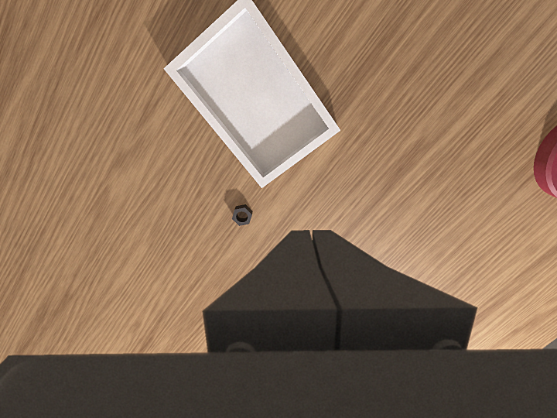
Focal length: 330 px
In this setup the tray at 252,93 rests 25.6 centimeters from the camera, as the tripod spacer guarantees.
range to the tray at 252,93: 25.6 centimeters
